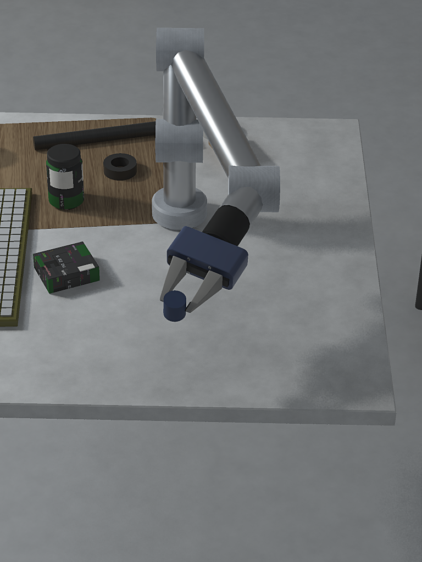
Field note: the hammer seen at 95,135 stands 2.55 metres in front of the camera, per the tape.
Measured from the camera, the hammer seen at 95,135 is 2.55 metres away.
